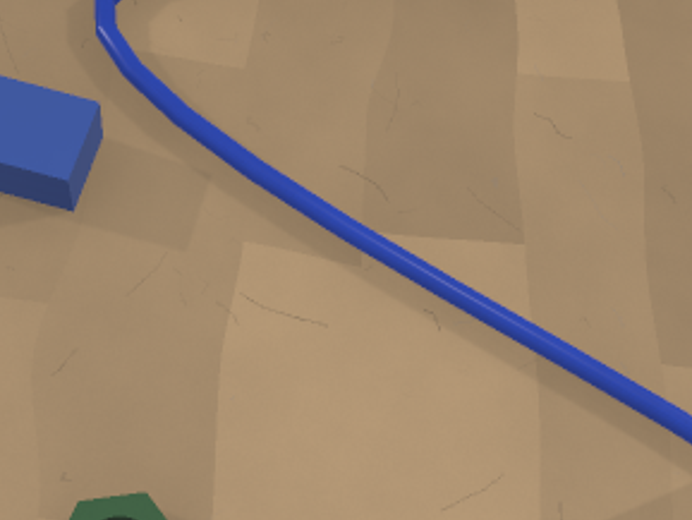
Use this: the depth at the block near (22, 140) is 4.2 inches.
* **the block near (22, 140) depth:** 4.2 inches
